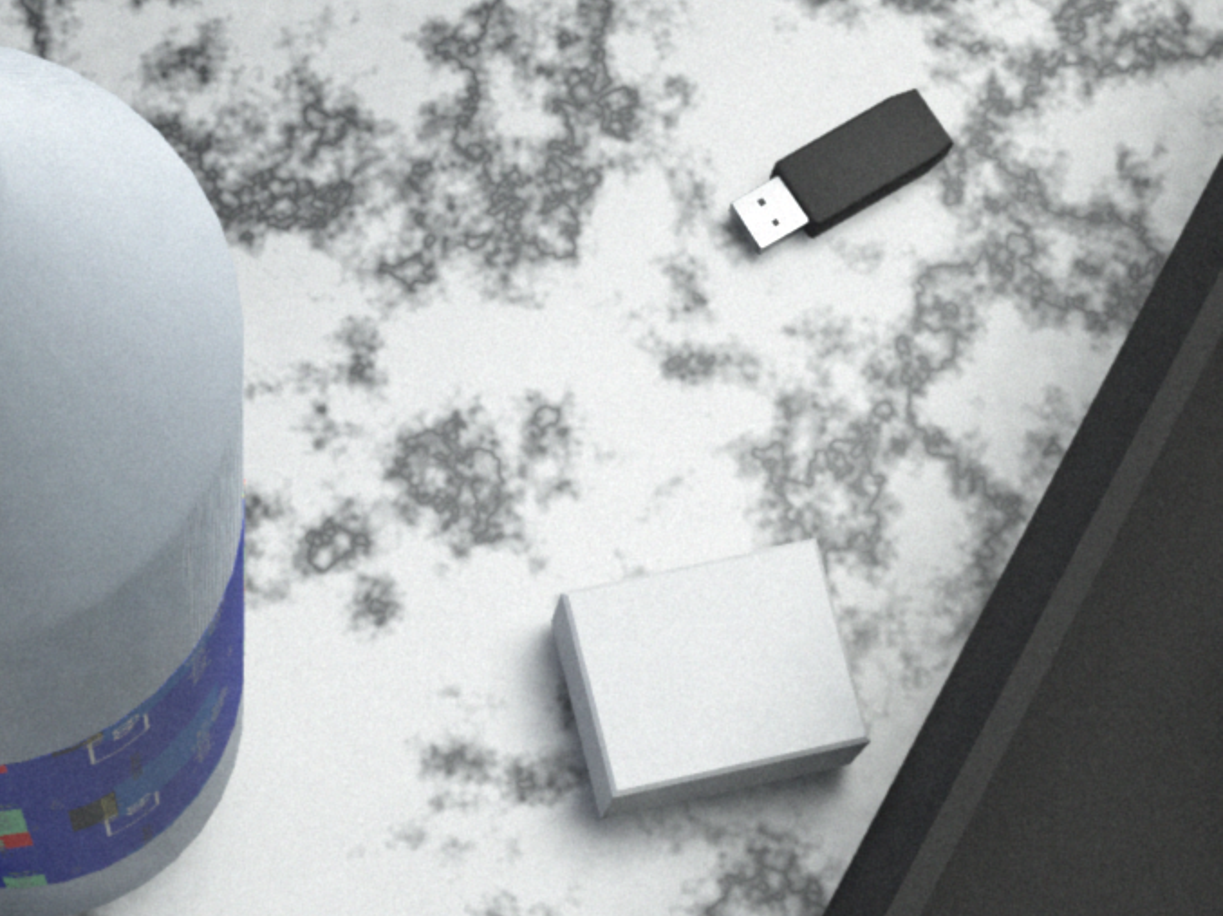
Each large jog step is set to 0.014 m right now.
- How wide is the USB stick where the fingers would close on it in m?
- Around 0.018 m.
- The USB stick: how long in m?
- Around 0.048 m.
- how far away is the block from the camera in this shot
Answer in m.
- Around 0.655 m.
